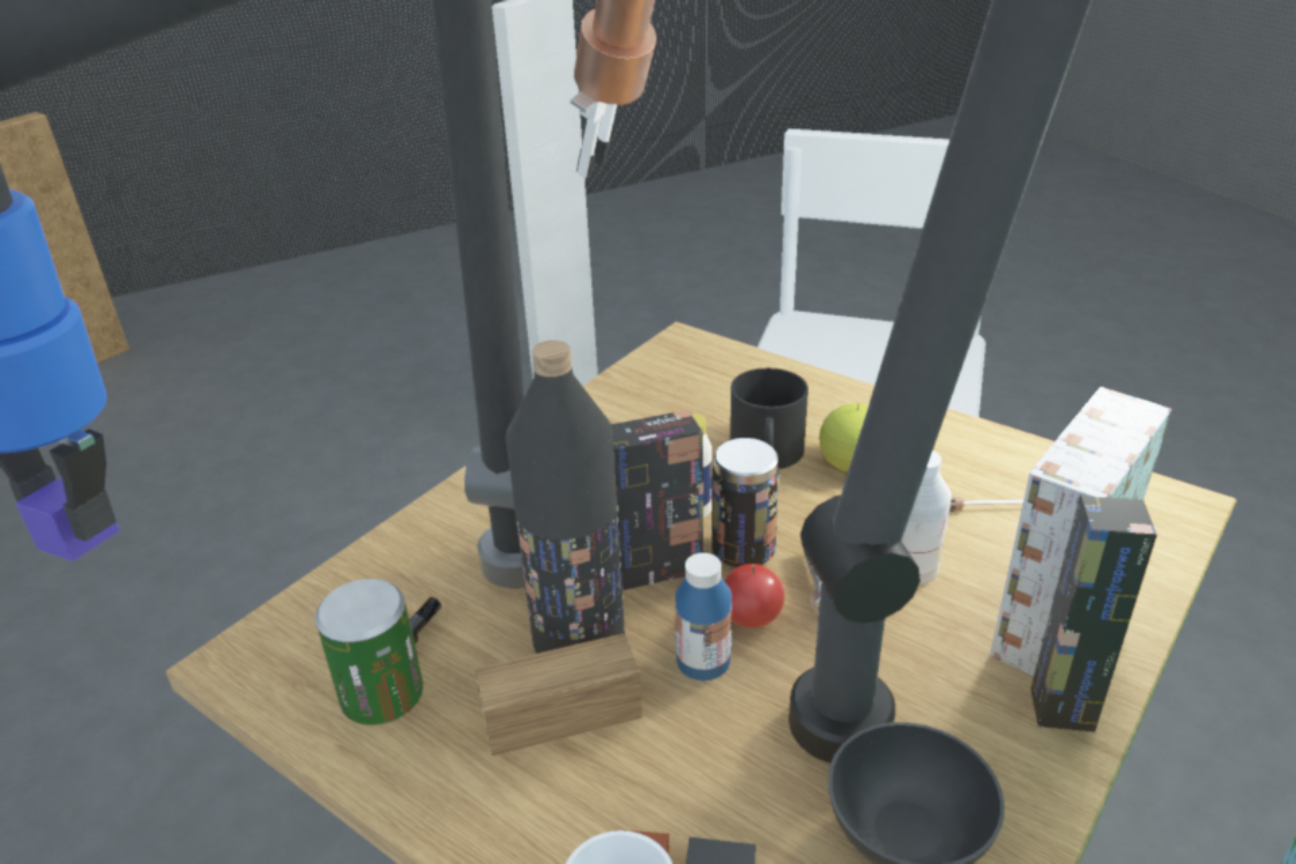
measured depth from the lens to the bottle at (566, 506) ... 0.838 metres
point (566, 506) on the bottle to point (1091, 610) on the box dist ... 0.417 metres
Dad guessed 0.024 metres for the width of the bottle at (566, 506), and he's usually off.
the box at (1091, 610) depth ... 0.795 metres
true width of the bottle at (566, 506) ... 0.083 metres
